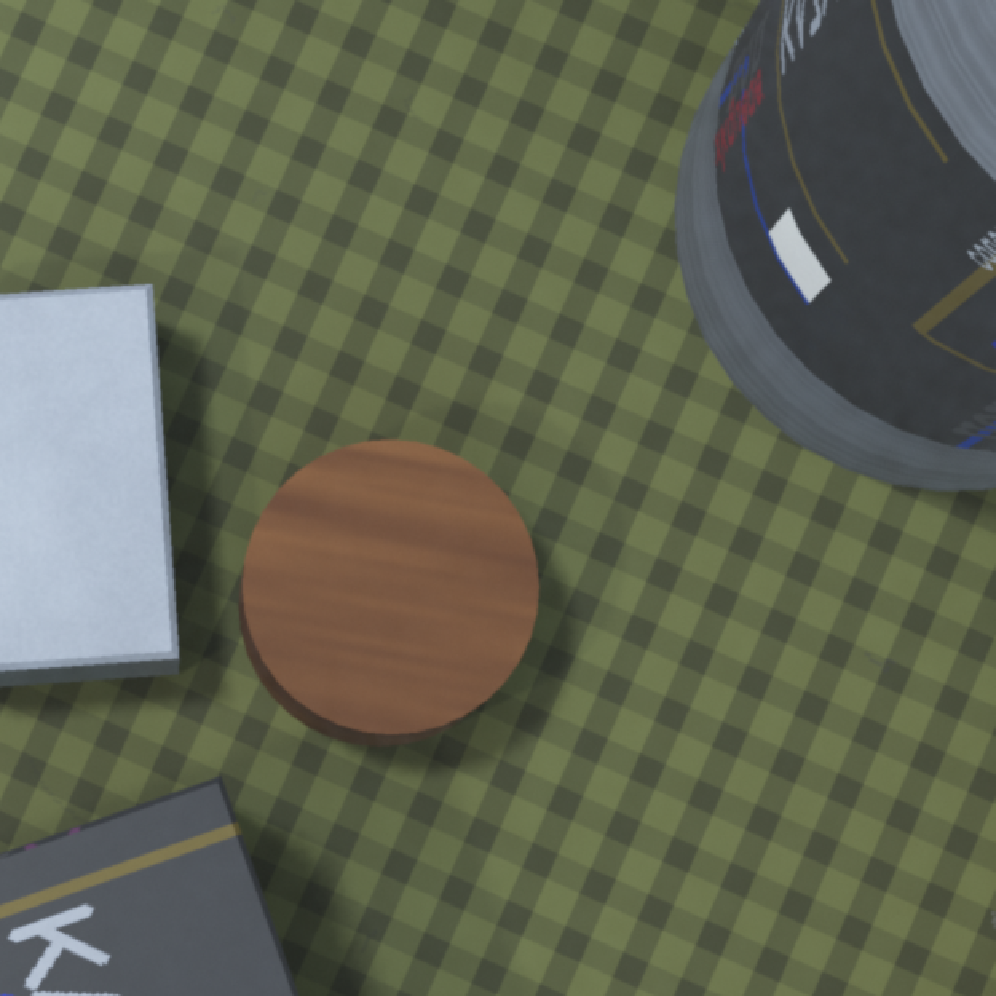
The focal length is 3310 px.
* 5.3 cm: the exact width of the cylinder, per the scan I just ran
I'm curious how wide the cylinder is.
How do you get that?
Real span ≈ 5.3 cm (given)
No estimate is needed, so the answer is 5.3 cm.
